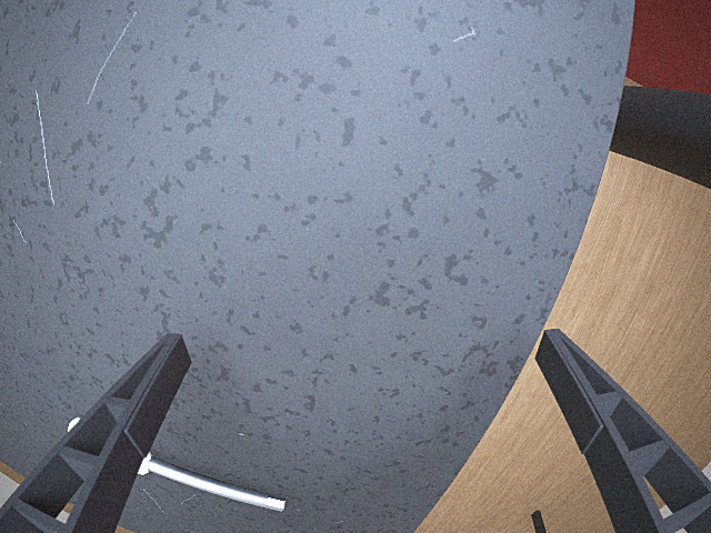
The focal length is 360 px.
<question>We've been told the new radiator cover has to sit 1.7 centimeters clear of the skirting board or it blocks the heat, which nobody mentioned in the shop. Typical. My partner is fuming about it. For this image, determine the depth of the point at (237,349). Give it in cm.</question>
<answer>Approx. 12.6 centimeters</answer>
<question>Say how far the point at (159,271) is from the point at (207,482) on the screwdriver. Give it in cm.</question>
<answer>Approx. 12.5 centimeters</answer>
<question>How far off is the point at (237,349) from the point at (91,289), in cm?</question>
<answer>Approx. 6.6 centimeters</answer>
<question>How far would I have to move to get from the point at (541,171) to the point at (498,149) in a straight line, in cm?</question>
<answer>Approx. 1.6 centimeters</answer>
